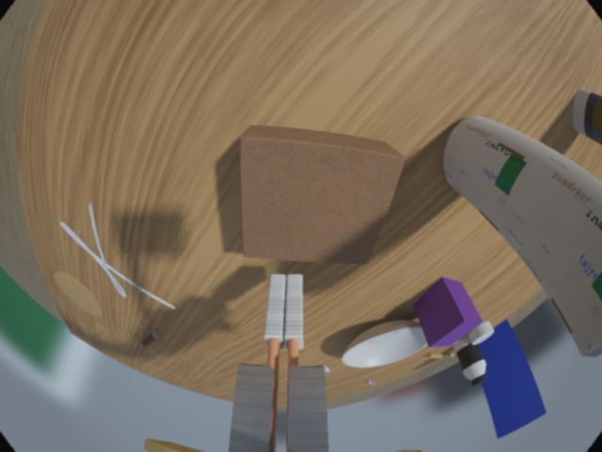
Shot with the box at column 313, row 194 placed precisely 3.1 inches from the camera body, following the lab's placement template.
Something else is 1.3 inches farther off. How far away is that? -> 4.4 inches.
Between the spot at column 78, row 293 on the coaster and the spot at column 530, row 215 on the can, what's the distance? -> About 13.5 inches.
